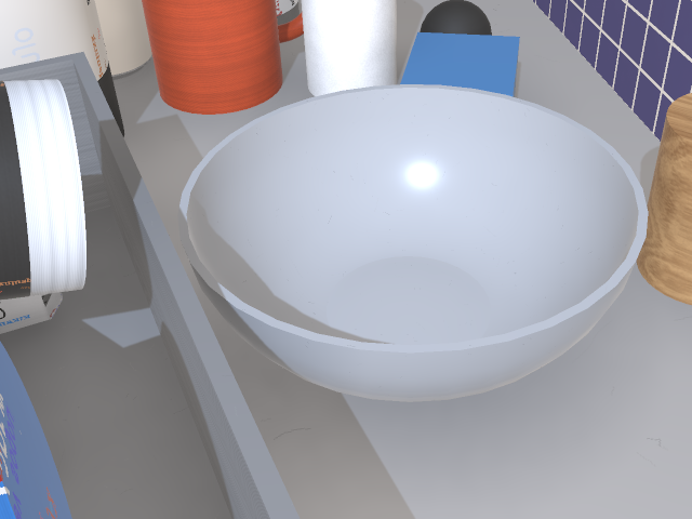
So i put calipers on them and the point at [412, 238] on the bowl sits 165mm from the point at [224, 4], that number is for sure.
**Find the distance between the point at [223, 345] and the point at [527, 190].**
~137mm

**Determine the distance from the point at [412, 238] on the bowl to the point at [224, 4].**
165mm

